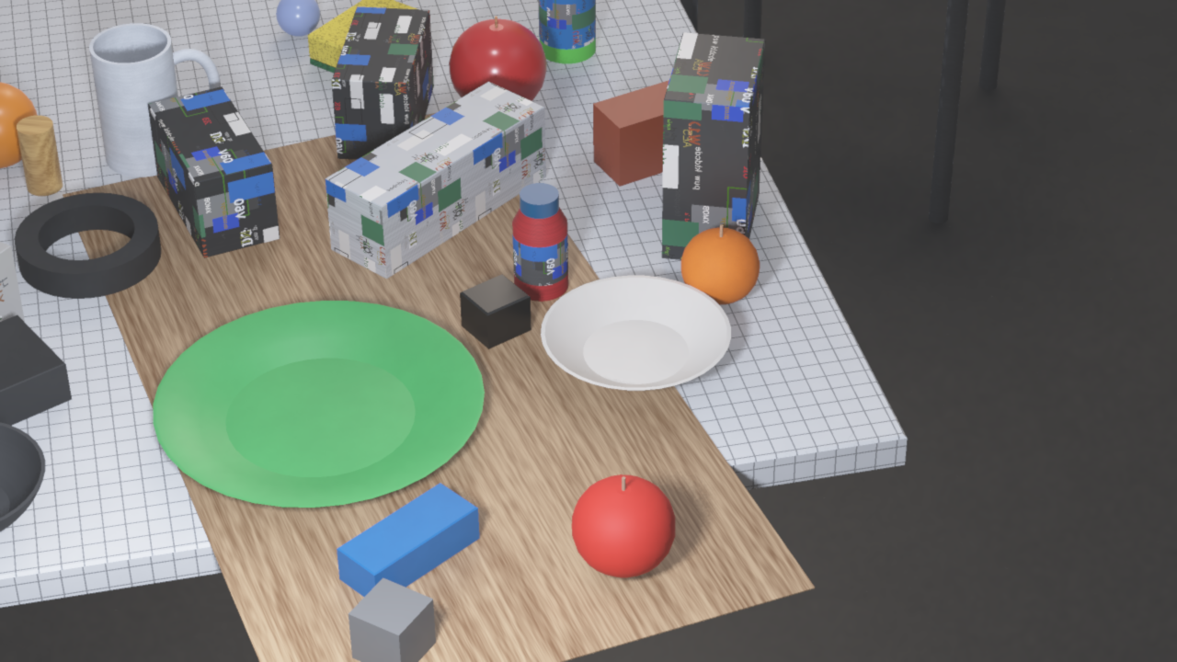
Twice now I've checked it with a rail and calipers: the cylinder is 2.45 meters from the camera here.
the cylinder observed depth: 2.45 meters
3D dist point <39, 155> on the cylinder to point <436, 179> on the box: 0.41 meters
